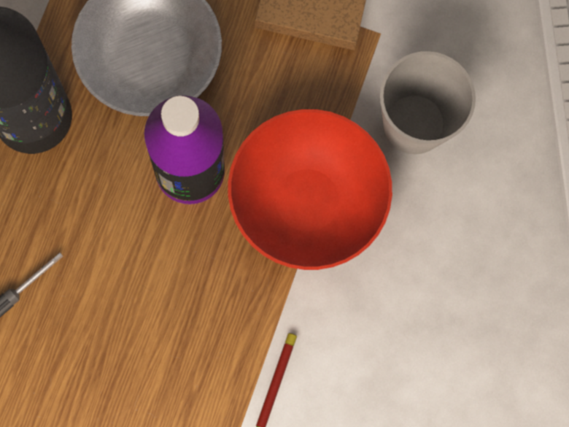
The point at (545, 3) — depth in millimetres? 1194 millimetres
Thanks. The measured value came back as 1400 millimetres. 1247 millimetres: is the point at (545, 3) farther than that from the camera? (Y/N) Y
